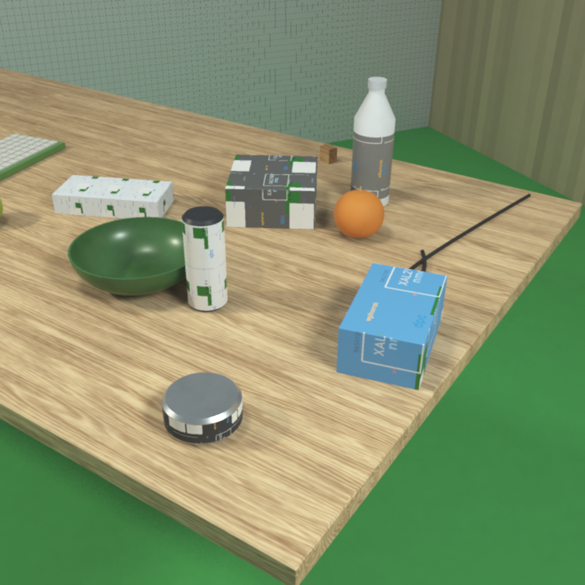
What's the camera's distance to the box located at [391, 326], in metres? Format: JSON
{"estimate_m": 0.833}
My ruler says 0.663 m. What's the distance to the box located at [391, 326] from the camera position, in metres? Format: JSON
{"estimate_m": 0.663}
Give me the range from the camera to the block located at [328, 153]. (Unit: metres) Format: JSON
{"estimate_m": 1.129}
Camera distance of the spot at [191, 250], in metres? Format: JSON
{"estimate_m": 0.736}
